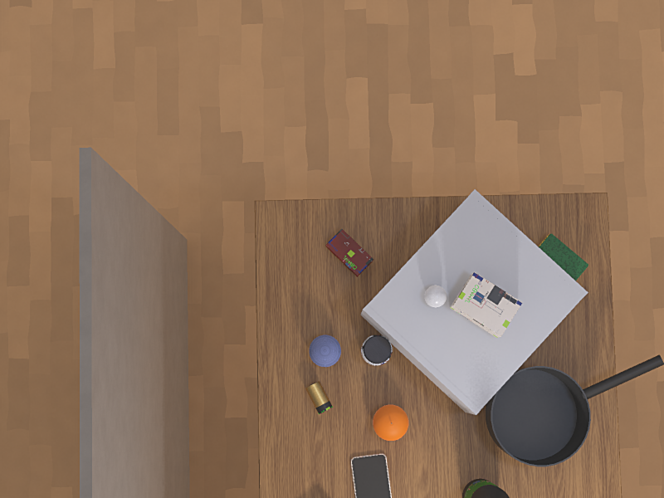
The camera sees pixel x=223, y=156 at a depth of 3.42m.
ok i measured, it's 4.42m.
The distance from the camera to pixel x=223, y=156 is 4.42m.
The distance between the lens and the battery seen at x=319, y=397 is 3.29m.
